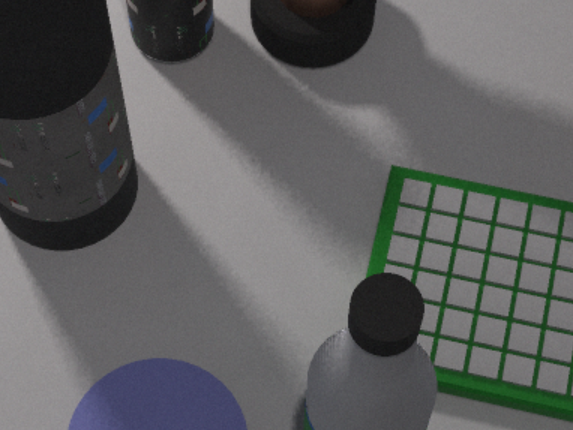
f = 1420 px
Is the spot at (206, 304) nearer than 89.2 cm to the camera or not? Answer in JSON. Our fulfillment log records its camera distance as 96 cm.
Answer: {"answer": false}
